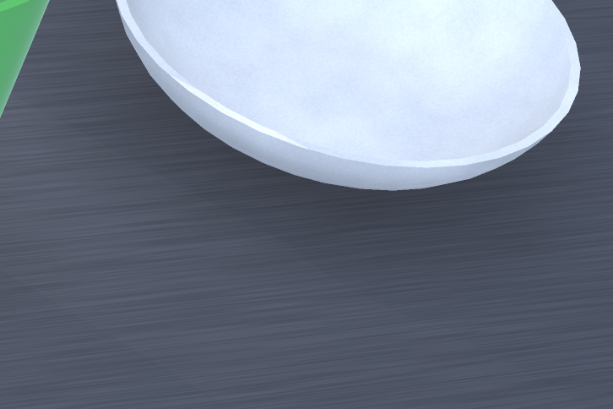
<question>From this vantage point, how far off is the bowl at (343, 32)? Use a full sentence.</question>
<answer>The distance from the camera to the bowl at (343, 32) is 1.36 m.</answer>
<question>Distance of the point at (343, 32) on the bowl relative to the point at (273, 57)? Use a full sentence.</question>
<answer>Taking depth into account, the point at (343, 32) on the bowl and the point at (273, 57) are 0.03 m apart.</answer>
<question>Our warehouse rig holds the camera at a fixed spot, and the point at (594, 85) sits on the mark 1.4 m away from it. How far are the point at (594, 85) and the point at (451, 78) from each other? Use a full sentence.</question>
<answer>From the point at (594, 85) to the point at (451, 78) it is 0.05 m.</answer>
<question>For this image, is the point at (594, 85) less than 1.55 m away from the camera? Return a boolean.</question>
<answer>True</answer>
